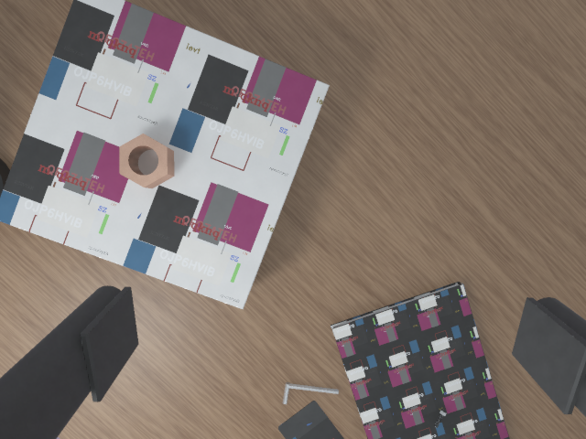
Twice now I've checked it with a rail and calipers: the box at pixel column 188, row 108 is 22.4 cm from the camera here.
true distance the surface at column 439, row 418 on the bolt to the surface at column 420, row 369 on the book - 4.3 cm.
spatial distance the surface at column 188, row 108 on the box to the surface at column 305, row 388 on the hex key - 23.7 cm.
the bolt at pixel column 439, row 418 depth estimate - 29 cm.
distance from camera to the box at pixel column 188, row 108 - 22.4 cm.
